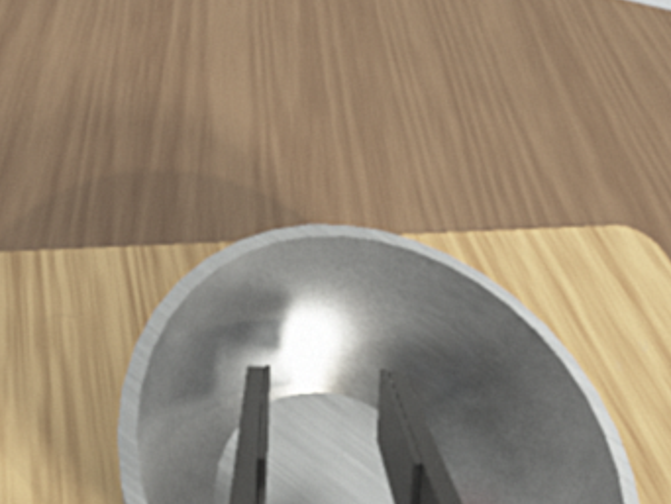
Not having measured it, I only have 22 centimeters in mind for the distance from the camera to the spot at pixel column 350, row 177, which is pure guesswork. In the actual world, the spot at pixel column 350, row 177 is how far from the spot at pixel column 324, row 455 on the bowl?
9.4 centimeters
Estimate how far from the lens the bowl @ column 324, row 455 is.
16.6 centimeters
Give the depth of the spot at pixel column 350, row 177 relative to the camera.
23.1 centimeters
